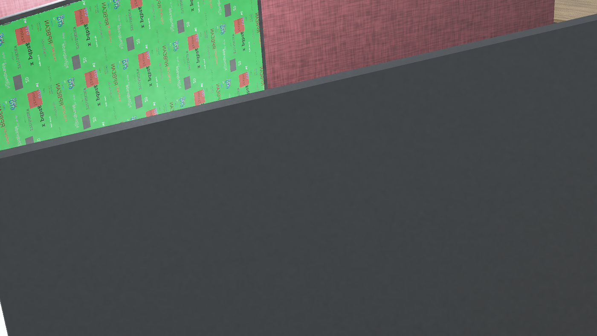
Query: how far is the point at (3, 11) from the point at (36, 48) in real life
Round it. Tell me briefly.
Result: Roughly 0.5 m.
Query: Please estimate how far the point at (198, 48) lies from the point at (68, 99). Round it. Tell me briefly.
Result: About 0.3 m.
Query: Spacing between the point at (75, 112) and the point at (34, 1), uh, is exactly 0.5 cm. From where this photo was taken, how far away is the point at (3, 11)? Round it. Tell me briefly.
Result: 2.1 m from the camera.
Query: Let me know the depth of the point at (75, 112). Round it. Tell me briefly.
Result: 1.7 m, roughly.
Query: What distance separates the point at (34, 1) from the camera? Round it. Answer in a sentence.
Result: It's roughly 2.1 m from the lens.
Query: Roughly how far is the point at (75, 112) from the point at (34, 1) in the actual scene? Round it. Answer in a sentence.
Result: Roughly 0.5 m. The 0.5 cm figure must have the wrong number or unit.
